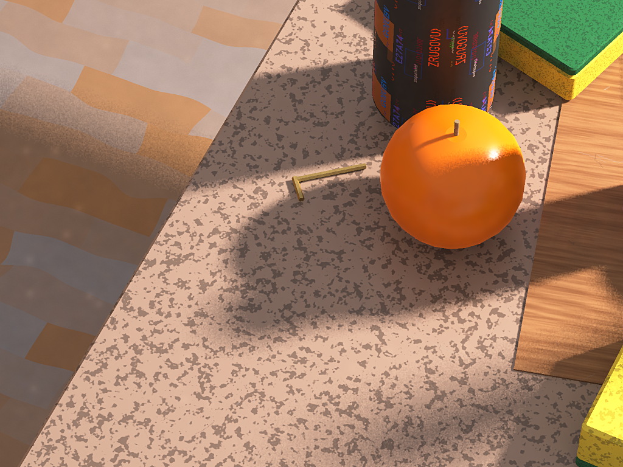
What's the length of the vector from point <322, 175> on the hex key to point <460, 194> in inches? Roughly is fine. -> about 4 inches
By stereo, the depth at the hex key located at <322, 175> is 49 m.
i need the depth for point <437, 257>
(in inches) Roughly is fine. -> about 47 inches
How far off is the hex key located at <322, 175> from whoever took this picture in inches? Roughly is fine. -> That 49 m doesn't fit this picture. I'd estimate 49 inches.
